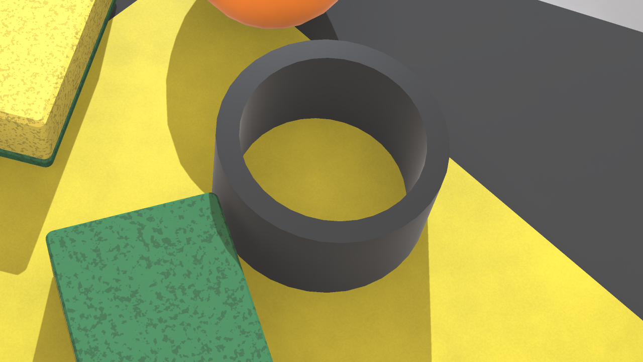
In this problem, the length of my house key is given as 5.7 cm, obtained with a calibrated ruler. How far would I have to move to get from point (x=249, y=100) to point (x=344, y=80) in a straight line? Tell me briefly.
The straight-line distance between point (x=249, y=100) and point (x=344, y=80) is 4.8 cm.
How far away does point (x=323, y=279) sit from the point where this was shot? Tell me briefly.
Point (x=323, y=279) is at a depth of 47.9 cm.
